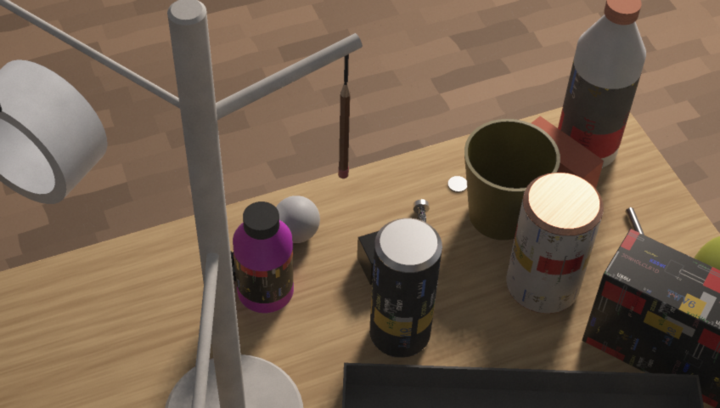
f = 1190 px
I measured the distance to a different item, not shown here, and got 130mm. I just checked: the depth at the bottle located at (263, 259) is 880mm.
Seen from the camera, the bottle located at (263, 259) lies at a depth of 880mm.
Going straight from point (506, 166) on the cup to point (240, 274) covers 246mm.
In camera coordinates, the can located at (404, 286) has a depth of 832mm.
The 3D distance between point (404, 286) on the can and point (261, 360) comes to 134mm.
